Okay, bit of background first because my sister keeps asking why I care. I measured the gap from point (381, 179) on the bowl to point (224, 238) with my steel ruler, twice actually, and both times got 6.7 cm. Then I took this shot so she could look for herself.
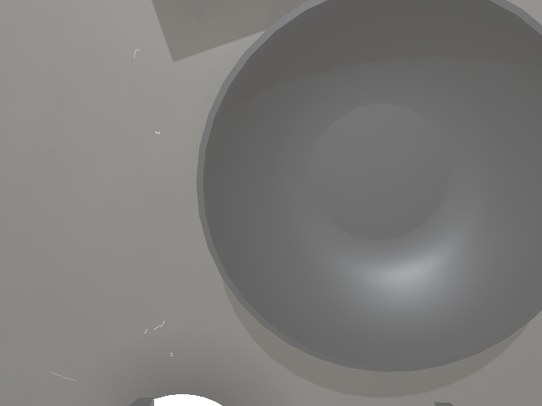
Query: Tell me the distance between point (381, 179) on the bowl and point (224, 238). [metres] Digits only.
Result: 0.067
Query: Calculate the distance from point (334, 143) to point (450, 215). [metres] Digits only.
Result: 0.055
